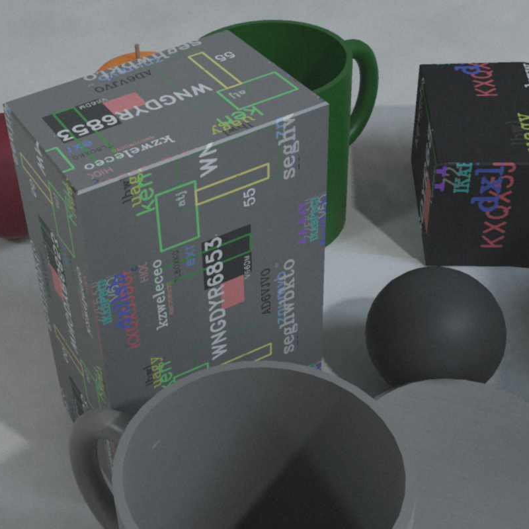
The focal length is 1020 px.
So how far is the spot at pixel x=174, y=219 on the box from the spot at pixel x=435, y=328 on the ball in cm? 13.3
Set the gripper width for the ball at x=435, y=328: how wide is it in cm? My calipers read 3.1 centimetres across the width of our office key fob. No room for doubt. 5.5
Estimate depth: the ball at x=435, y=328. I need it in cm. 40.2
